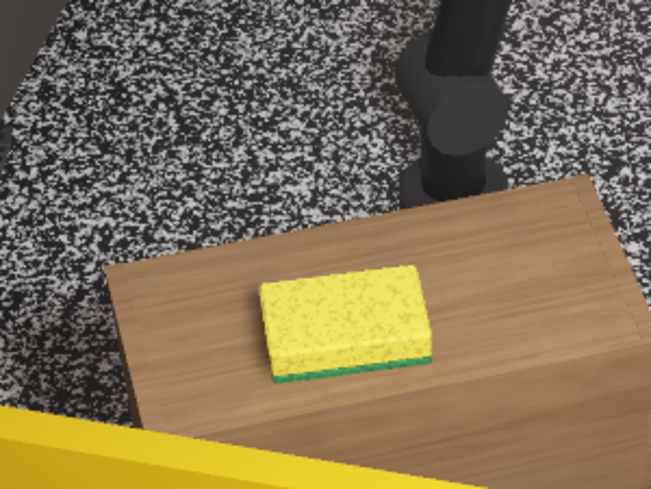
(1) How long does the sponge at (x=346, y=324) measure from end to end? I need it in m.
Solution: It measures roughly 0.1 metres.
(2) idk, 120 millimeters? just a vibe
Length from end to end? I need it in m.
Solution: My estimate is 0.1 metres.
